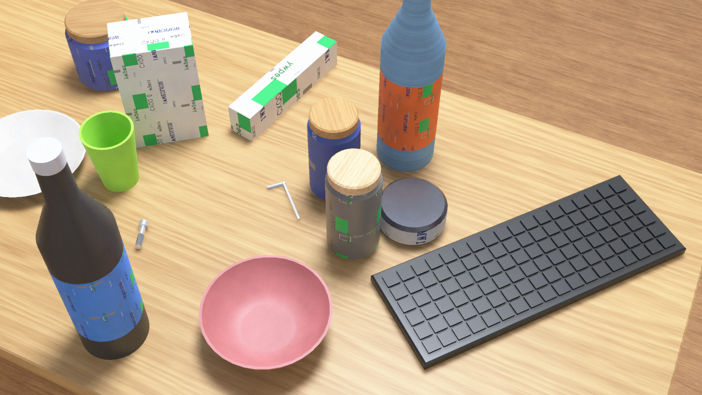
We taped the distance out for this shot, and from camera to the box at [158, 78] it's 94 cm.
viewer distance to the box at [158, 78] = 94 cm
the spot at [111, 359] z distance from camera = 84 cm
